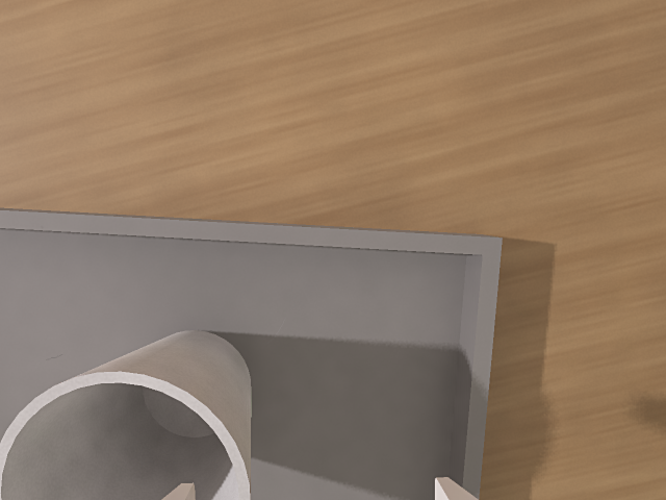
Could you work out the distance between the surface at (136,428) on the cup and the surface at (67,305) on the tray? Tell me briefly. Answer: Roughly 6 cm in a straight line.
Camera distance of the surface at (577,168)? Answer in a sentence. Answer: The surface at (577,168) sits about 21.3 cm away.
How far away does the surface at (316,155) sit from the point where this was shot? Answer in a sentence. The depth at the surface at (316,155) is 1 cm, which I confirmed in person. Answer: Roughly 20.9 cm. The 1 cm figure must have the wrong number or unit.
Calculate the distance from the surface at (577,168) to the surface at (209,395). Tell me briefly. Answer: Around 17.2 cm.
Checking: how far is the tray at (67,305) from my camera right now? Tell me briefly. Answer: Around 20.7 cm.
